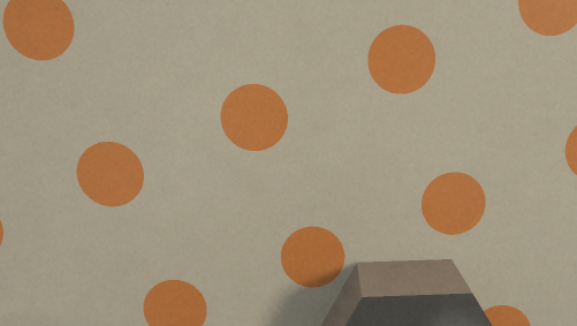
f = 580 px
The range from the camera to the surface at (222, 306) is 5 in.
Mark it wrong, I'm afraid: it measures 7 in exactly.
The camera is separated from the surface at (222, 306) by 7 in.
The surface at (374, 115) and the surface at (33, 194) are 4 in apart.
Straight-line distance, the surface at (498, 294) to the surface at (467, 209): 1 in.
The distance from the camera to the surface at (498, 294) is 7 in.
